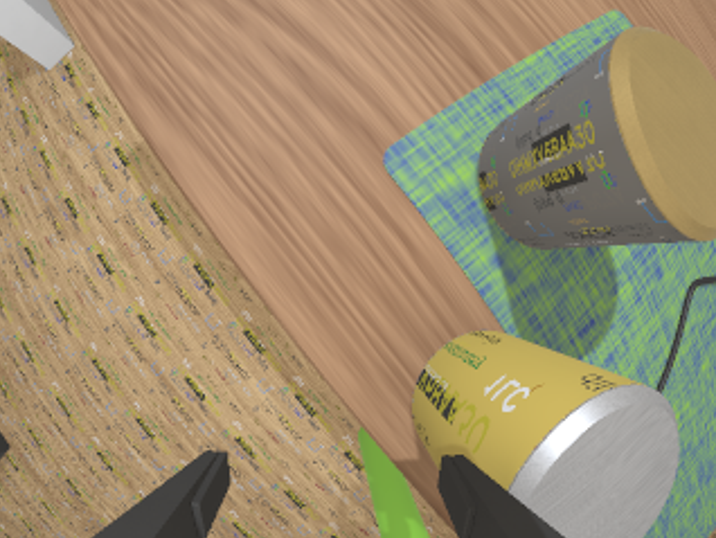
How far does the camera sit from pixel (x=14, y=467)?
962 millimetres
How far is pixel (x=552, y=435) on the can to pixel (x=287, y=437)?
1138 millimetres
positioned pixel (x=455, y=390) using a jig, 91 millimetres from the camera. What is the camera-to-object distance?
91 millimetres
